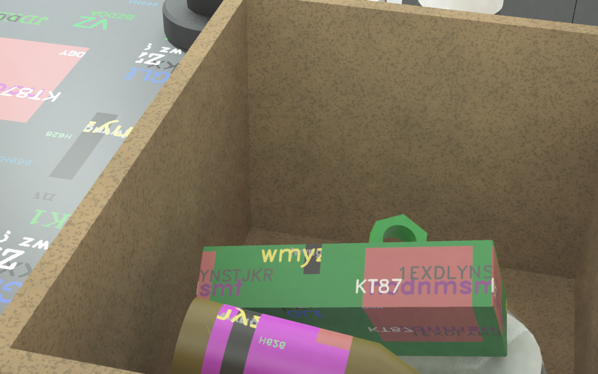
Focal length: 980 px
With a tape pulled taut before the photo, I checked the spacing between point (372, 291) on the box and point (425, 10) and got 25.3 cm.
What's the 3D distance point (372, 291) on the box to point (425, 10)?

25.3 cm.

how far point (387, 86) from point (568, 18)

Approx. 161.9 cm.

